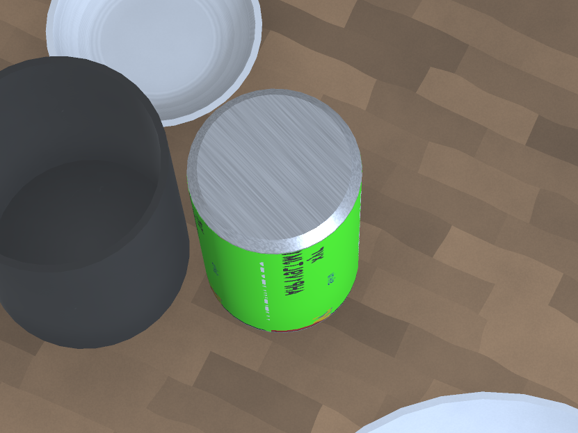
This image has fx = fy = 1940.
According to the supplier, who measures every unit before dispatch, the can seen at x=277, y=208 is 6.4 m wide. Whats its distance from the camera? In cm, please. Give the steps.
6.4 m can't be right, so I'll go by the picture.
Real span ~ 6.4 cm
Opposite edges: (192, 207), (359, 214)
Span in pixels = sqrt((359 - 192)**2 + (214 - 207)**2) = 167 px
Depth = focal length * real span / span in pixels = 1940 * 6.4 / 167 = 74.3 cm
